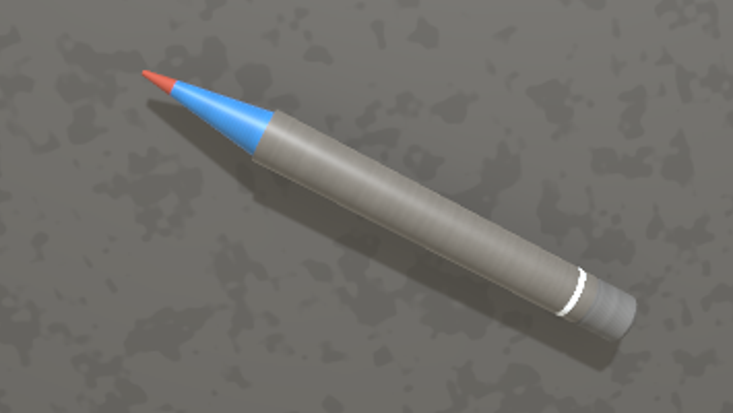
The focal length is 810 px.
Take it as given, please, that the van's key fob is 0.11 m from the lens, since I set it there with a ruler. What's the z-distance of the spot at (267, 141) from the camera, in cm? 14.6
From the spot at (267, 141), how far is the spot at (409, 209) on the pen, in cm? 2.8
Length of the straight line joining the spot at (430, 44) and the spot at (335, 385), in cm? 7.2
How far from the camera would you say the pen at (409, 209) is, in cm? 14.8
